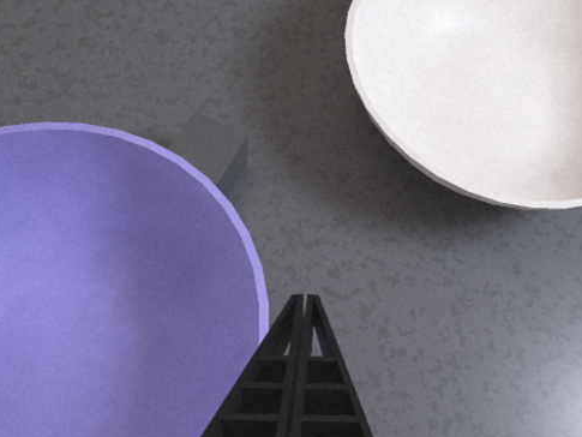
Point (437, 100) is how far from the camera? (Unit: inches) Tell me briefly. Maybe 11.8 in.
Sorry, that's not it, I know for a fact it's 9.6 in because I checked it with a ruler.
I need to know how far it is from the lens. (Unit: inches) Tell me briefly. It's 9.6 in, as stated.
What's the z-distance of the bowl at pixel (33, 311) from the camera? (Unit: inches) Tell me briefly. The camera is 7.8 in from the bowl at pixel (33, 311).
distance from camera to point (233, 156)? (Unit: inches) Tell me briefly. That's 8.1 in.
